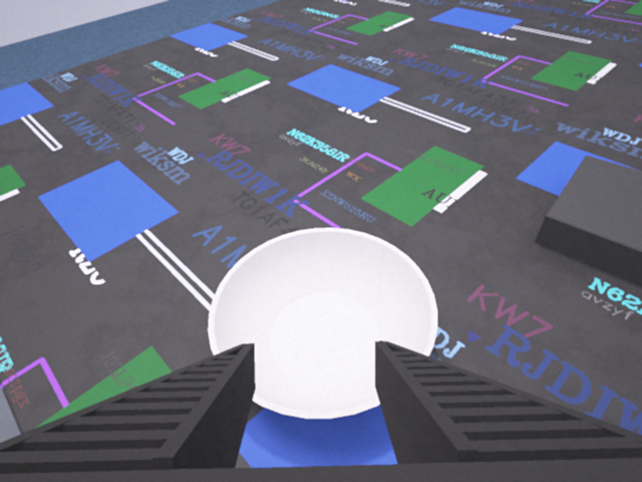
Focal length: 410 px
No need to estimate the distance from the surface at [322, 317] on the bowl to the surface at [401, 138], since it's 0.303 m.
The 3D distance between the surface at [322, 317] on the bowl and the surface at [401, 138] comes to 0.303 m.
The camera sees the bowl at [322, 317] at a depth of 0.342 m.
